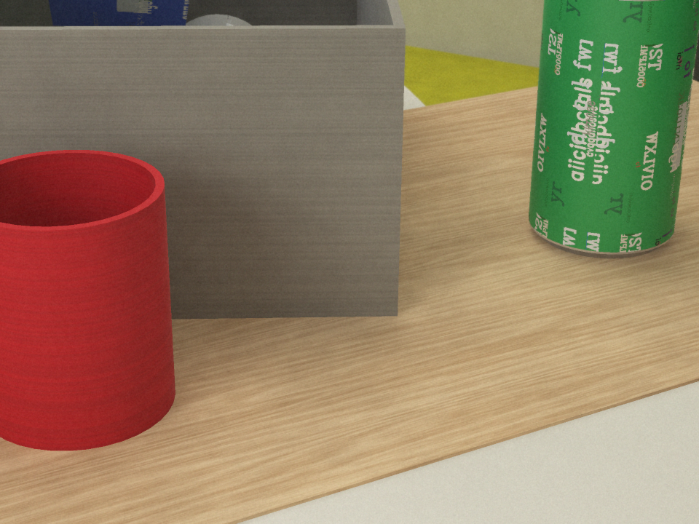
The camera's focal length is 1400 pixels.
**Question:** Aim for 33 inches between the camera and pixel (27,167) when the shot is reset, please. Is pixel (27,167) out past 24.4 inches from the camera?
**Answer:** No.

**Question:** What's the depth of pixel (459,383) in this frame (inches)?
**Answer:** The distance from the camera to pixel (459,383) is 20.5 inches.

